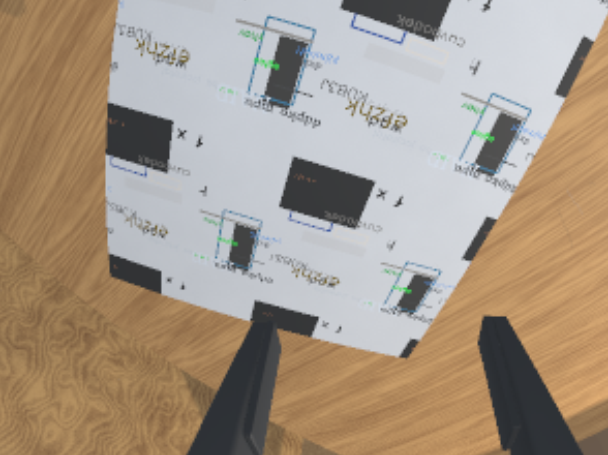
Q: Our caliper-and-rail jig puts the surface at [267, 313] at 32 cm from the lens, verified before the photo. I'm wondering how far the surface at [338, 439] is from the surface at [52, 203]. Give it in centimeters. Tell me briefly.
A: 36.1 cm
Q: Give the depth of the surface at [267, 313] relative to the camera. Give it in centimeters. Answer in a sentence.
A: The camera is 32 cm from the surface at [267, 313].
